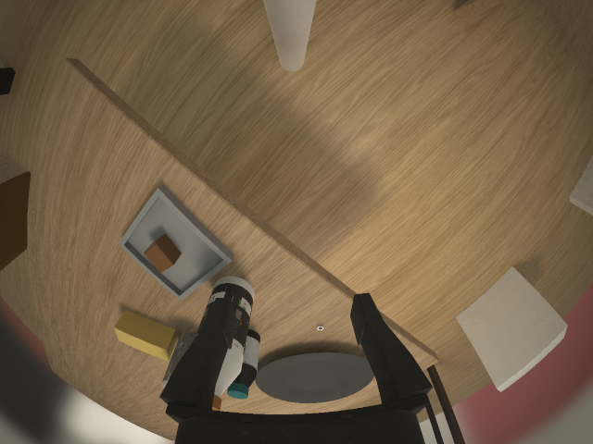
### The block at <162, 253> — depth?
254 mm.

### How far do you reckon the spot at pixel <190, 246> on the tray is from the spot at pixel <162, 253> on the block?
39 mm.

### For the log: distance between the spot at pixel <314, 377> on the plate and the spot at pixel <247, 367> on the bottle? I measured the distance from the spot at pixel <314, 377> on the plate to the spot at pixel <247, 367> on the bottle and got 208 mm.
208 mm.

